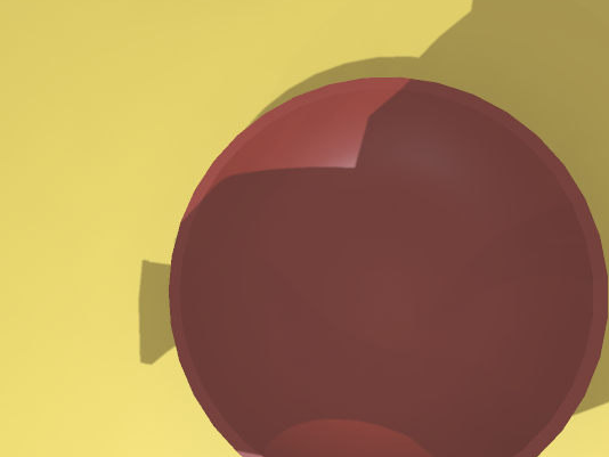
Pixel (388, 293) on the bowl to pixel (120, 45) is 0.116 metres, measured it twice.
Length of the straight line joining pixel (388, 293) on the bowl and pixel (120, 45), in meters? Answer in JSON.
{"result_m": 0.116}

